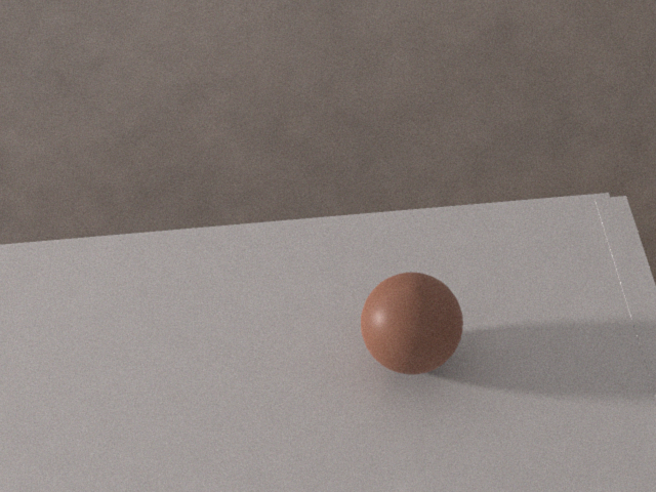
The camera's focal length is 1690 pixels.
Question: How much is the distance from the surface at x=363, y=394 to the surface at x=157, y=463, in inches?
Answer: 4 inches.

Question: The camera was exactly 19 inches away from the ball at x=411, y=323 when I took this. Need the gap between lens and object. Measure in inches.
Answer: 19 inches.

